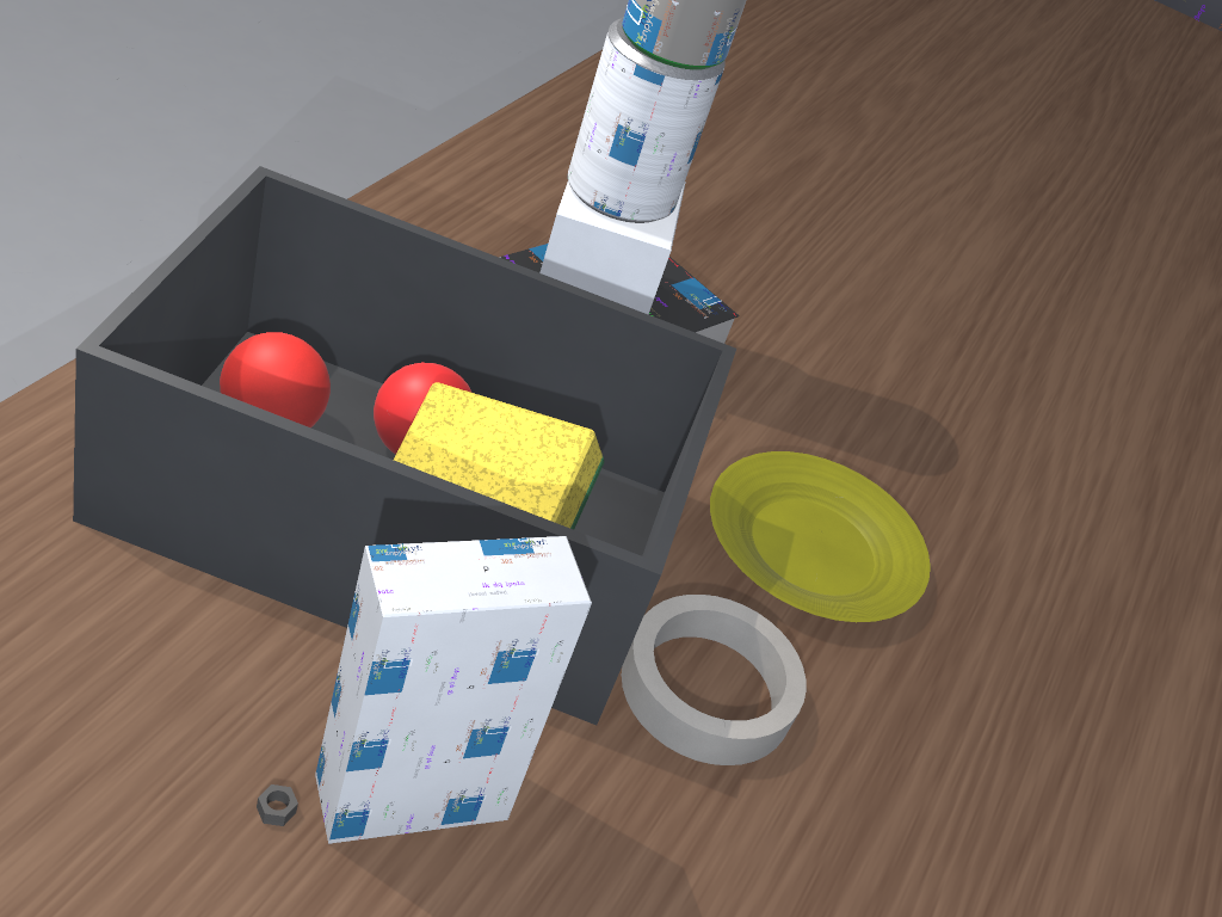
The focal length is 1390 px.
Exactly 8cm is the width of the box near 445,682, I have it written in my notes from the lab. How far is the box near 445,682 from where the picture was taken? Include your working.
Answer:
Physical size ≈ 8.0 cm (from the question)
Edge pixels: (338, 666), (549, 712)
Size in the image = √((549 - 338)² + (712 - 666)²) = 216 px
Depth = focal length · physical size / size in the image = 1390 · 8.0 / 216 = 51.5 cm
